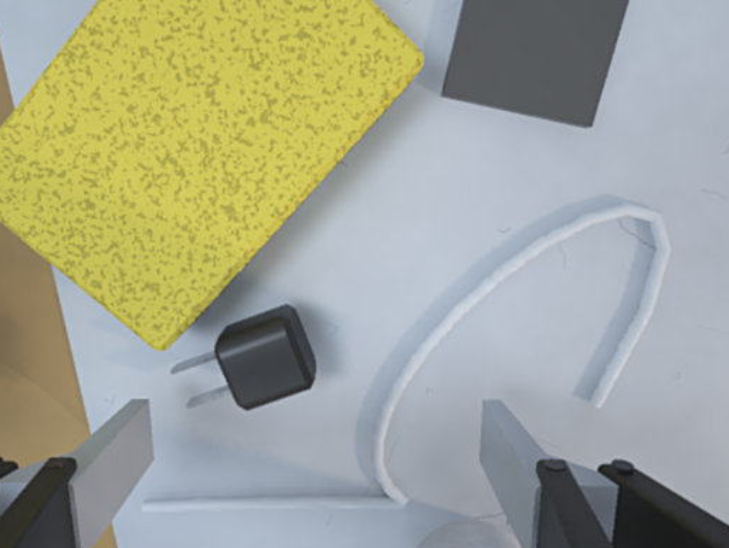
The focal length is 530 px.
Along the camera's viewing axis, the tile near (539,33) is 17 cm out.
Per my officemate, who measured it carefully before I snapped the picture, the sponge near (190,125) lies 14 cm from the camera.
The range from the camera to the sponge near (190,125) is 14 cm.
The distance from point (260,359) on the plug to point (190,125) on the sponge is 7 cm.
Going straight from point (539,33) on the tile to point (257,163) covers 9 cm.
